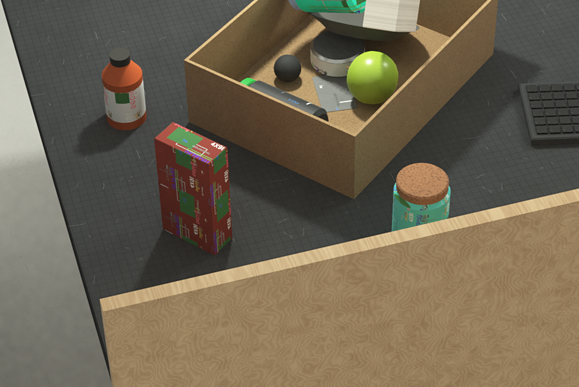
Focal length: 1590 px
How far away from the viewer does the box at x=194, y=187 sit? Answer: The camera sees the box at x=194, y=187 at a depth of 2.14 meters.
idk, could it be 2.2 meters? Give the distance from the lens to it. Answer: The distance from the camera to the box at x=194, y=187 is 2.14 meters.
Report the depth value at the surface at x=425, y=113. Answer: Measured from the camera, the surface at x=425, y=113 is 2.38 meters away.
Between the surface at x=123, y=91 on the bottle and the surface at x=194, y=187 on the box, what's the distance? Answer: Measured point to point, the surface at x=123, y=91 on the bottle and the surface at x=194, y=187 on the box are 0.28 meters apart.
